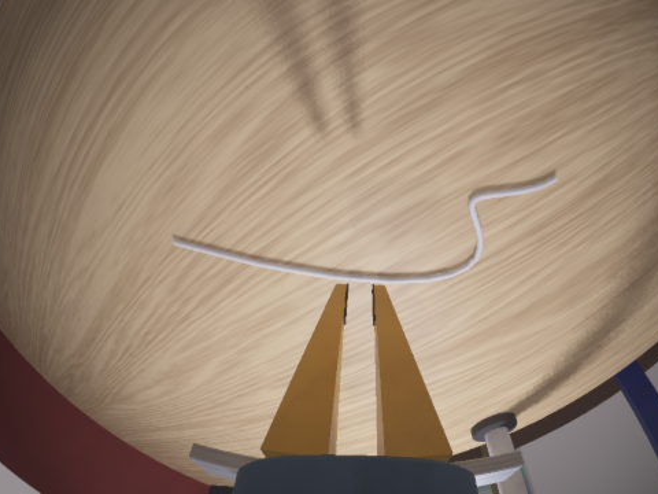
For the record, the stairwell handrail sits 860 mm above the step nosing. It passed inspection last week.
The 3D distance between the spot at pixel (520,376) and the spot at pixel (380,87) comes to 414 mm.
